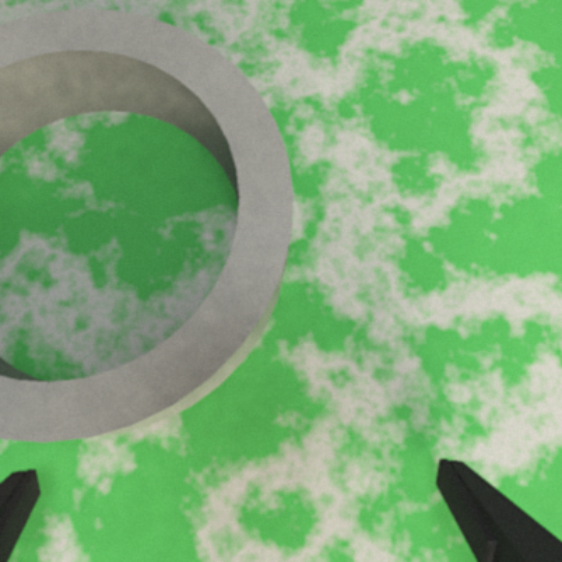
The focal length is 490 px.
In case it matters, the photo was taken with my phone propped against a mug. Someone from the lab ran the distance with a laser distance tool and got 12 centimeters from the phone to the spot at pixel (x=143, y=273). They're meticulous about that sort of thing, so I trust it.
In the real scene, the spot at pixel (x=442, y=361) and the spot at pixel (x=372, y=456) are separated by 2.7 centimeters, point to point.
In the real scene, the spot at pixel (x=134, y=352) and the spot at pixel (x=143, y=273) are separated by 2 centimeters, point to point.
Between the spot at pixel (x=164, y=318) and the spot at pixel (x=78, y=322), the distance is 2.1 centimeters.
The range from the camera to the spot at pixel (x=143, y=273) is 12 centimeters.
